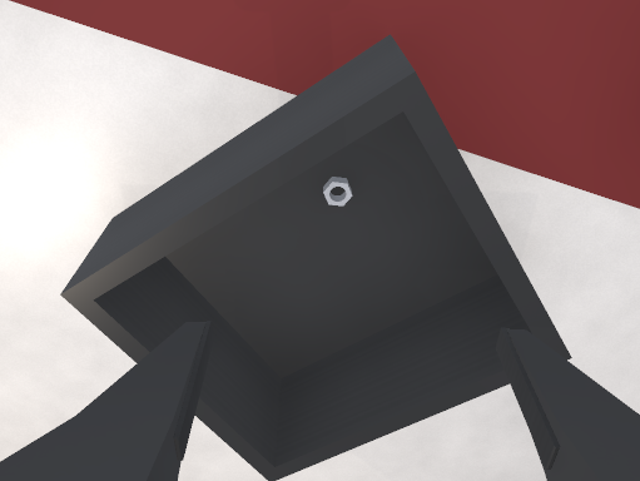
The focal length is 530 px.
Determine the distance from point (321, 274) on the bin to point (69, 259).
108 millimeters
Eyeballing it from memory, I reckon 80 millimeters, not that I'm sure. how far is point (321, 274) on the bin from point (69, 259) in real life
108 millimeters
